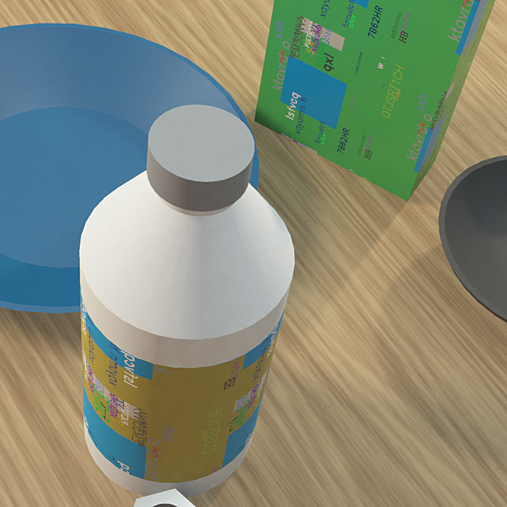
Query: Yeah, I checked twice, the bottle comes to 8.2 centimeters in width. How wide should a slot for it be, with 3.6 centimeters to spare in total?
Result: That would be 11.8 centimeters.
